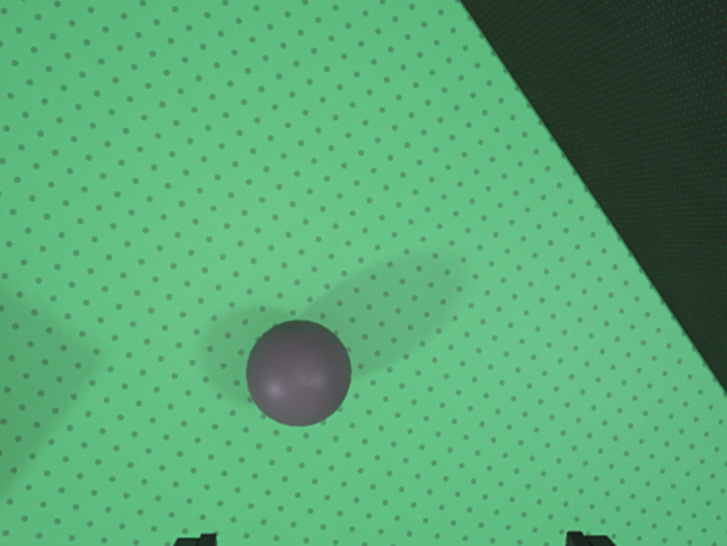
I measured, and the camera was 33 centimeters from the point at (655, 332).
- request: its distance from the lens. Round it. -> 33 centimeters
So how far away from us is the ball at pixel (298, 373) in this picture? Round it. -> 26 centimeters
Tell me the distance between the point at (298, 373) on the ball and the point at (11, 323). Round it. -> 12 centimeters
